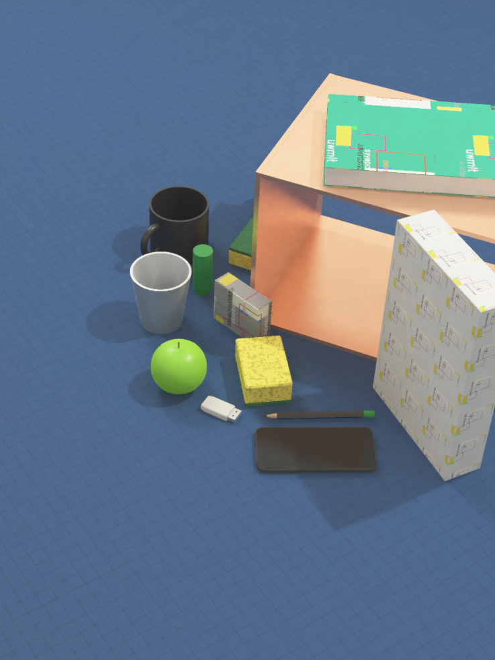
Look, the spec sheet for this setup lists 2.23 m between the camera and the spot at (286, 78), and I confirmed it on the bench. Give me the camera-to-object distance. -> 2.23 m
